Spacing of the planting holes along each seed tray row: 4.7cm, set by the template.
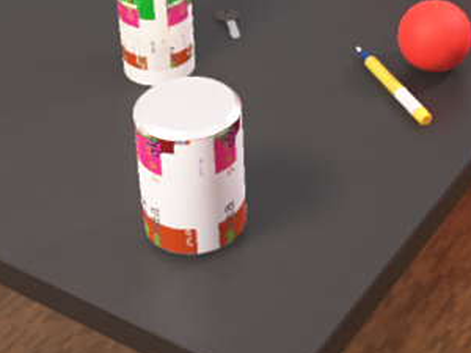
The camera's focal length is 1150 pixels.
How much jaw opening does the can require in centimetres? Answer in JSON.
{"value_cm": 7.1}

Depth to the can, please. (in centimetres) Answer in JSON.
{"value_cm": 77.8}

